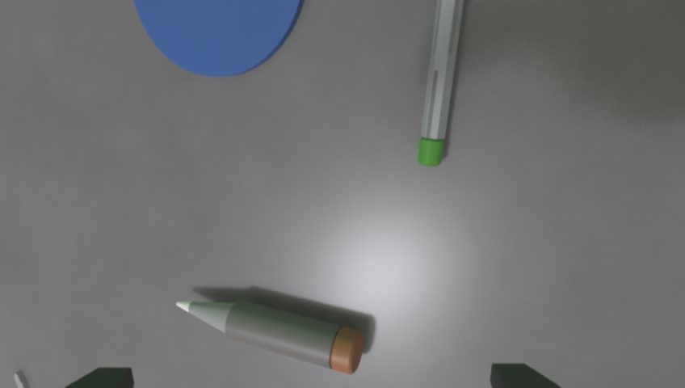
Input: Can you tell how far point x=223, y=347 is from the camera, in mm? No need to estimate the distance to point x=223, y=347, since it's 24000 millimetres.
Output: It looks closer to 242 millimetres, so I'd double-check that 24000 millimetres.
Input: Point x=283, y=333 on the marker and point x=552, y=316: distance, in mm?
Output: Looks like 112 millimetres.
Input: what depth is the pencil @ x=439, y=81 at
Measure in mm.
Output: Roughly 166 millimetres.
